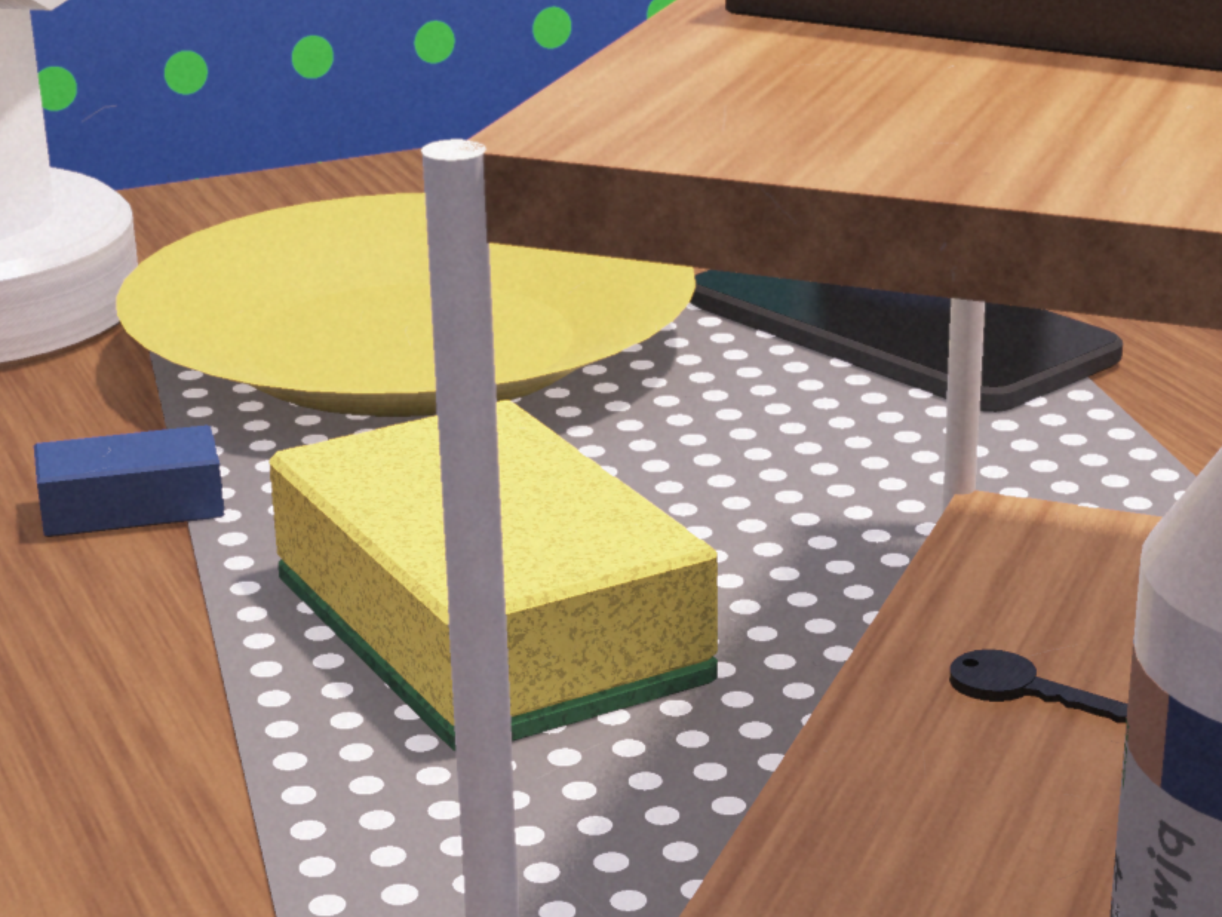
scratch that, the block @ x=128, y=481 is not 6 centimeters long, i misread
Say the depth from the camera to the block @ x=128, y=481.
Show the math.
True span ≈ 4.9 cm
Edges: (37, 490), (220, 471)
Span in pixels = √((220 − 37)² + (490 − 471)²) = 184 px
Focal length ≈ 2550 px
Depth = focal length × true span / span in pixels = 2550 × 4.9 / 184 = 67.9 cm
